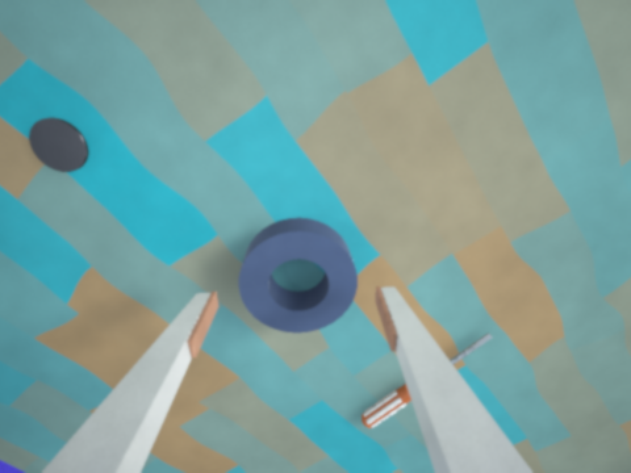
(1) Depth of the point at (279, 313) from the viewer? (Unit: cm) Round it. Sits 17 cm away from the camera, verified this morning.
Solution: 17 cm
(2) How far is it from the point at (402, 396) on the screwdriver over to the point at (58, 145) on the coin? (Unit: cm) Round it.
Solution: roughly 24 cm
